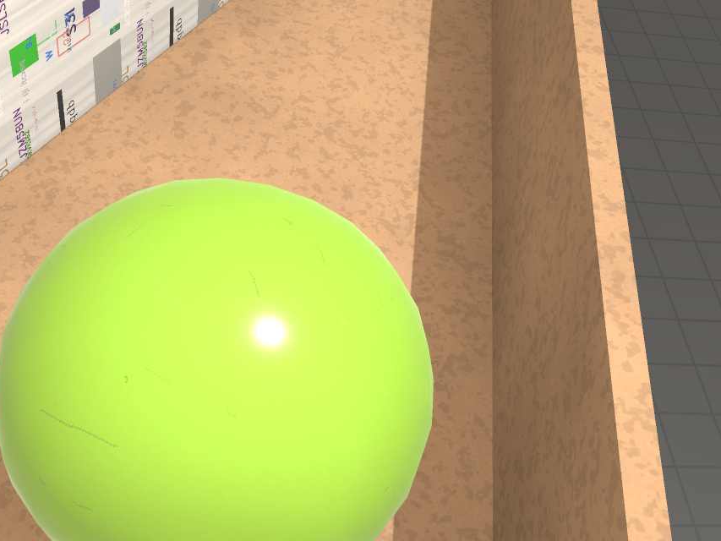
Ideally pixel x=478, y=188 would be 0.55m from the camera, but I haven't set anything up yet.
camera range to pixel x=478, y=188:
0.283m.
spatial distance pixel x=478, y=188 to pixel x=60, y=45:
0.128m.
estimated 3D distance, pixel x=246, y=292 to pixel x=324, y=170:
0.141m.
